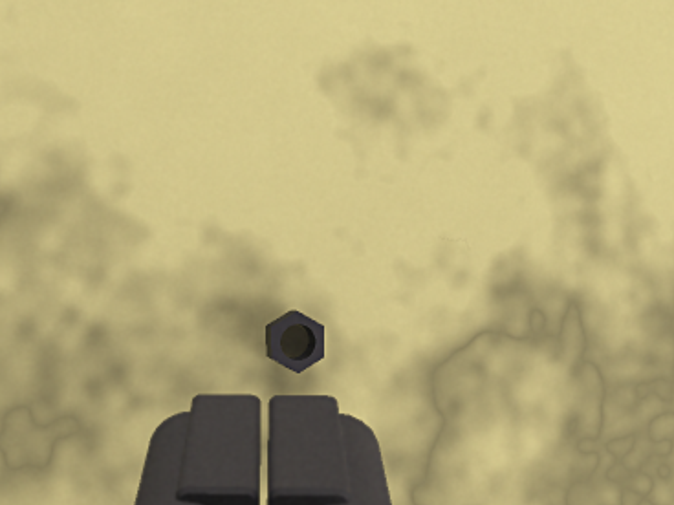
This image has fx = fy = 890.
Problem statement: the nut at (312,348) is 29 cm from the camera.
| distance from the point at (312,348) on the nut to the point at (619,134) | 14 cm |
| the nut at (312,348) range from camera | 29 cm |
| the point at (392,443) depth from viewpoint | 30 cm |
